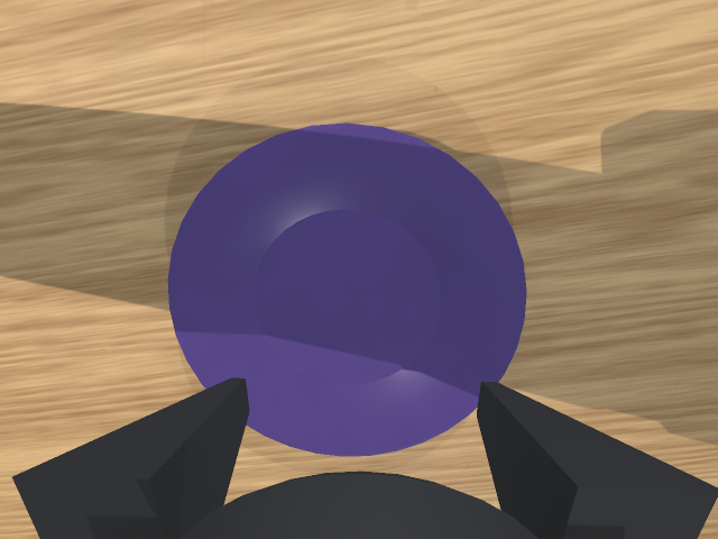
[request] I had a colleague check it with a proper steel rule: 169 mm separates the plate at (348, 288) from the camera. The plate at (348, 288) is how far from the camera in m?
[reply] You said it's 0.169 m.
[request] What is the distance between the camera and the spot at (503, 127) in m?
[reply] Depth: 0.149 m.
